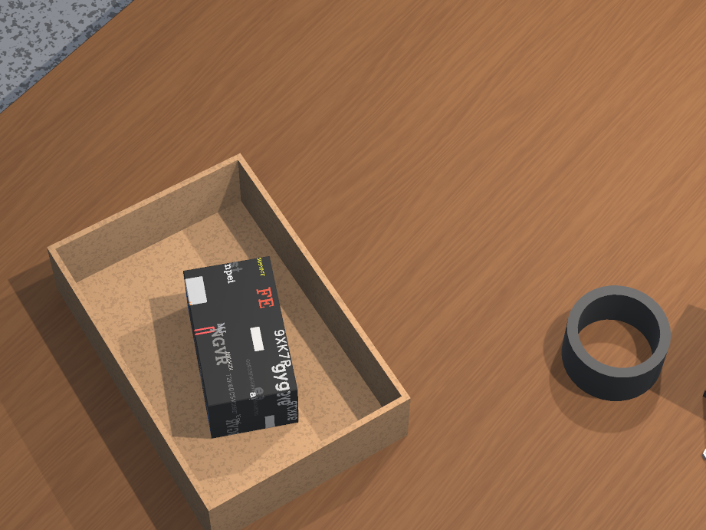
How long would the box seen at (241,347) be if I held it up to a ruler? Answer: close to 0.15 metres
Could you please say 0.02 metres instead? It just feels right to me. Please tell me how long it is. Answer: Around 0.15 metres long.
